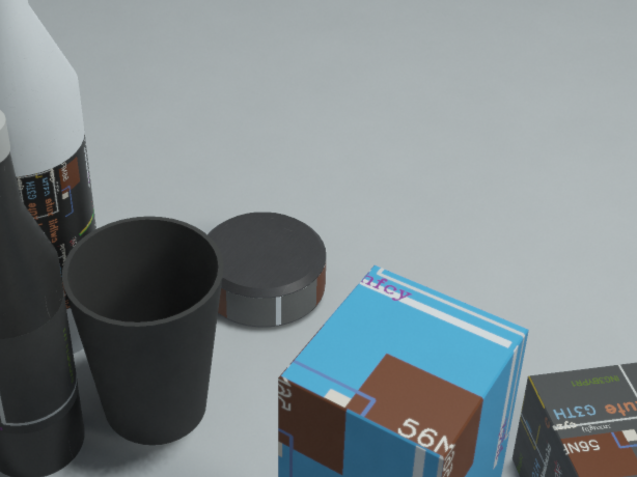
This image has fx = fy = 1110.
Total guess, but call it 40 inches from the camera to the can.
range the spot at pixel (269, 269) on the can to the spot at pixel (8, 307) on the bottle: 8.6 inches
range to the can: 28.6 inches
